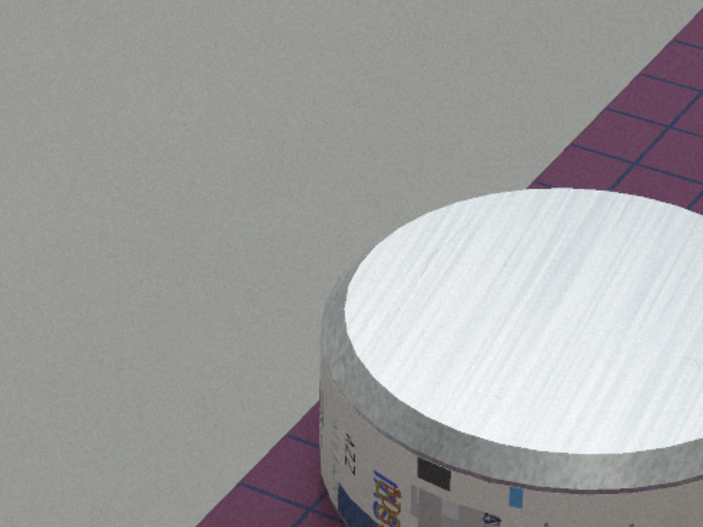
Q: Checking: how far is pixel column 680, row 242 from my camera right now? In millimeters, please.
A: 542 millimeters.
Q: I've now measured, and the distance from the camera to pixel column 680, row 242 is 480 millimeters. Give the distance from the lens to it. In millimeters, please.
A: 480 millimeters.
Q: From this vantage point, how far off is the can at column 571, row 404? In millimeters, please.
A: 446 millimeters.
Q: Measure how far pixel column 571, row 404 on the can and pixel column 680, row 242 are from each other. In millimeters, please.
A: 46 millimeters.
